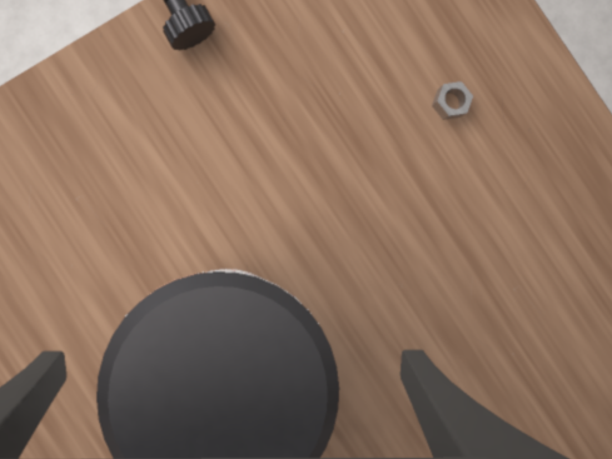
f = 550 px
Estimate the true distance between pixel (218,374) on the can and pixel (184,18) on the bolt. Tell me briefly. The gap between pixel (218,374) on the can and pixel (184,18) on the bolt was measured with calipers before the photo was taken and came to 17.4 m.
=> 17.4 m can't be right. It looks like about 17.4 cm.
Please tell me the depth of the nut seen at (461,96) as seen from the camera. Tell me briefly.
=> The depth is 28.3 cm.
